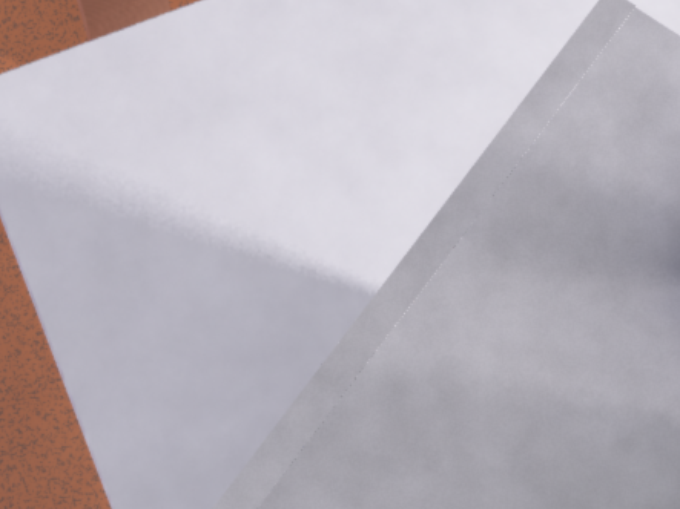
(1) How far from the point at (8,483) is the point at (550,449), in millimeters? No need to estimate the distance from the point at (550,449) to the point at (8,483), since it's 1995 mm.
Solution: 1995 mm.
